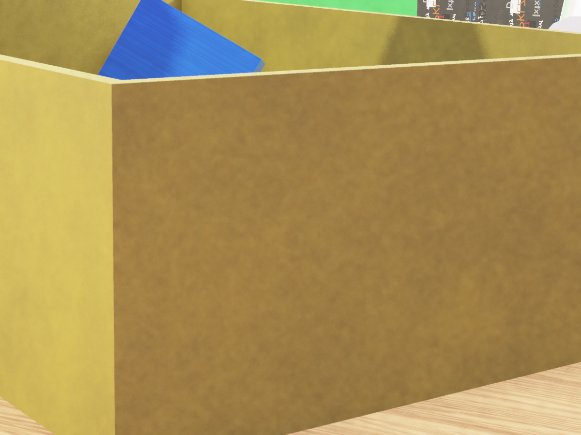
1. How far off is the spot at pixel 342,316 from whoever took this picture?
641 millimeters.
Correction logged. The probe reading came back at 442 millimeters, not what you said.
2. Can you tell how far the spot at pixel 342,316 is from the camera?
442 millimeters.
